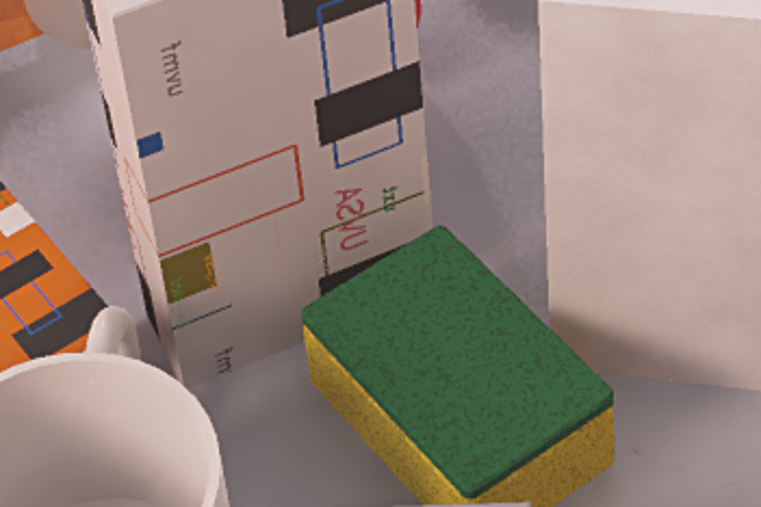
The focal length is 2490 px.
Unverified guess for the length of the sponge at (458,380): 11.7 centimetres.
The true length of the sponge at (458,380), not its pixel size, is 9.7 centimetres.
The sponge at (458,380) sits 77.6 centimetres from the camera.
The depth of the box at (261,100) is 75.8 centimetres.
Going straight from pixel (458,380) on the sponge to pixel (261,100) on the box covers 10.9 centimetres.
